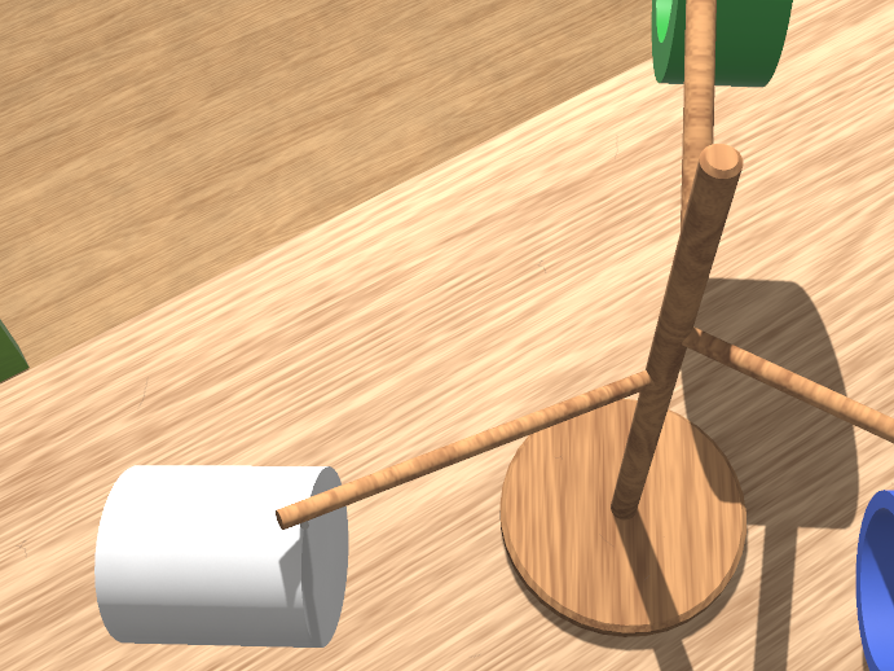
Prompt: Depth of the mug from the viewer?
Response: Around 46.2 cm.

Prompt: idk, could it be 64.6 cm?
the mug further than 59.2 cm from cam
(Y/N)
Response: N.

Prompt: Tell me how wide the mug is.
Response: Around 6.9 cm.

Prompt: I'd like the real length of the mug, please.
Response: Around 10.3 cm.

